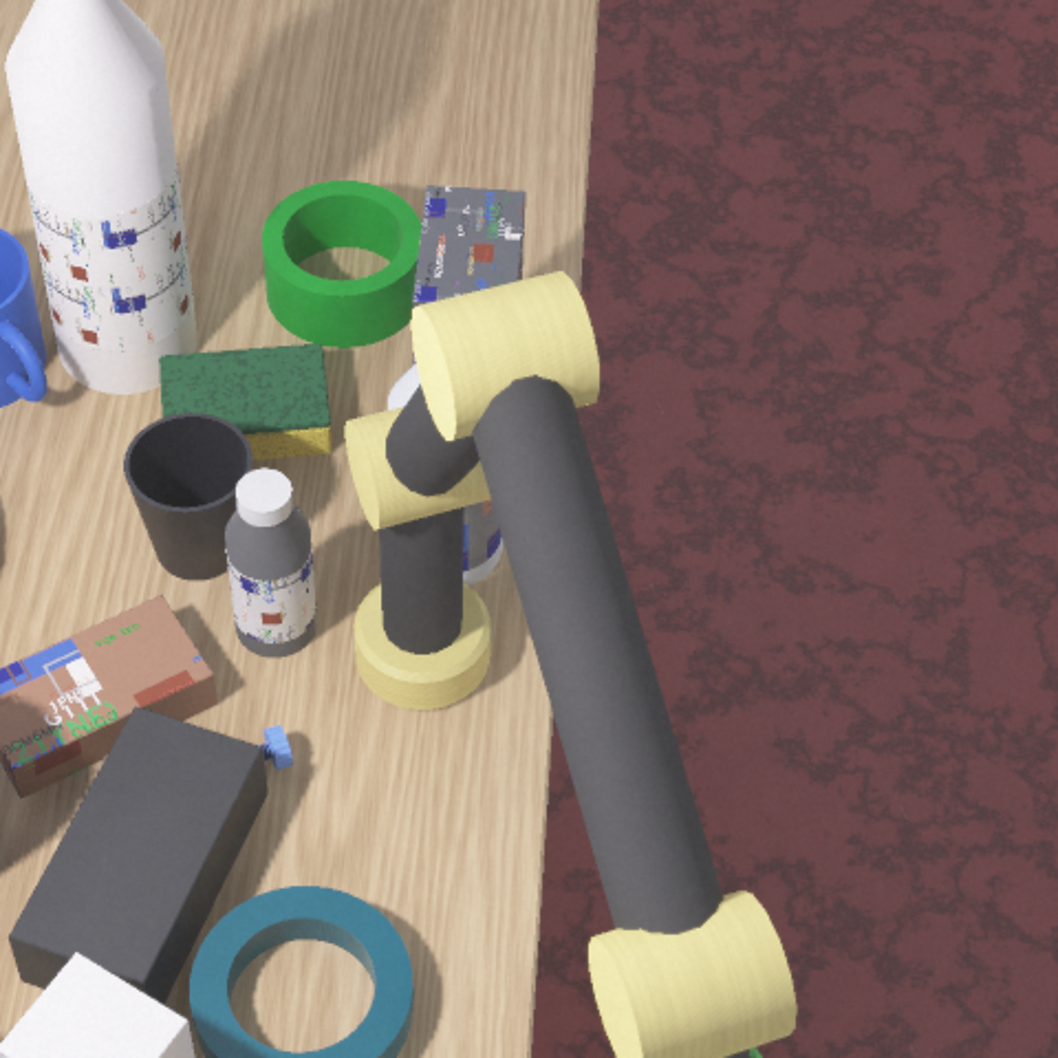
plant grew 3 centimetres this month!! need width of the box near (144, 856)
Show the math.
Distance ≈ 125.9 cm
Edges: (68, 827), (214, 900)
Span in the image = sqrt((214 - 68)^2 + (900 - 827)^2) = 163 px
Focal length ≈ 2400 px
Actual span = distance * span in the image / focal length = 125.9 * 163 / 2400 = 8.6 cm
